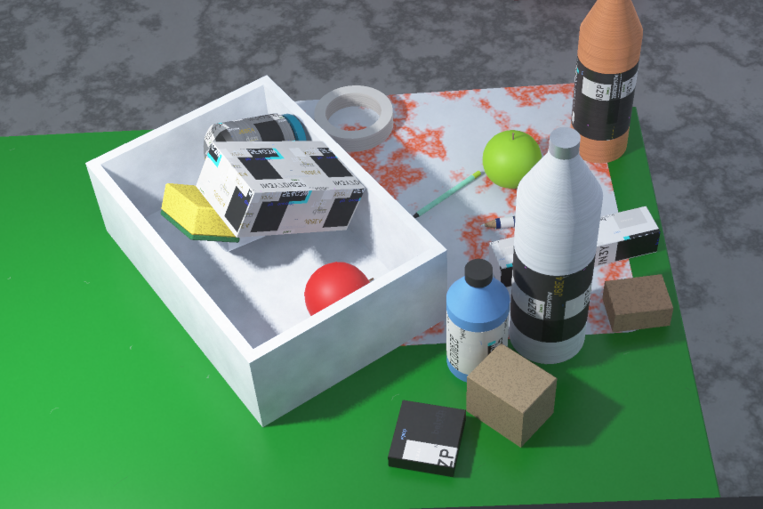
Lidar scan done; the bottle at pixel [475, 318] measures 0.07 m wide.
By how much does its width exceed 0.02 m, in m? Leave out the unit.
0.05
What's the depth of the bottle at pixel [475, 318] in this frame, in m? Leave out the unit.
1.42
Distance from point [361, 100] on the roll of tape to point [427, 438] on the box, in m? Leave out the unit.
0.6
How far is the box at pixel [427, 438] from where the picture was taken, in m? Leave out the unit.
1.44
